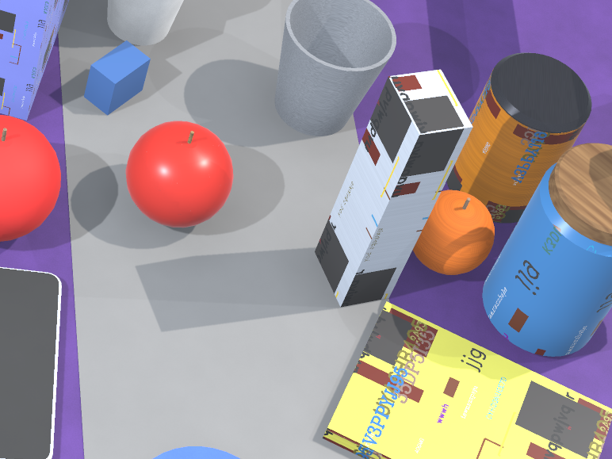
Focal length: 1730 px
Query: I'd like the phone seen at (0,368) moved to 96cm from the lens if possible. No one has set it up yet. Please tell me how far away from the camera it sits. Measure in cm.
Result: 107.2
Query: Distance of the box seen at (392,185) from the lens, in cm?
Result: 108.3
